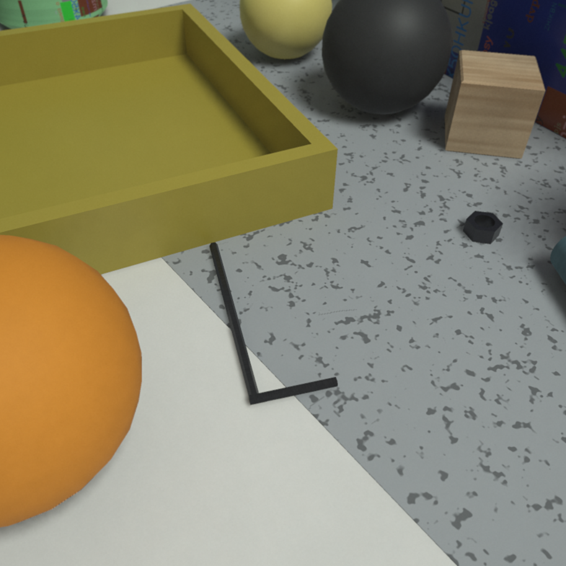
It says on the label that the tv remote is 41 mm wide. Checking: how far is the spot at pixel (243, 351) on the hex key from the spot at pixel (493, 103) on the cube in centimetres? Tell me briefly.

~17.2 centimeters

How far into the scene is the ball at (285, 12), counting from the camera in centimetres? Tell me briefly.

Around 32.6 centimeters.

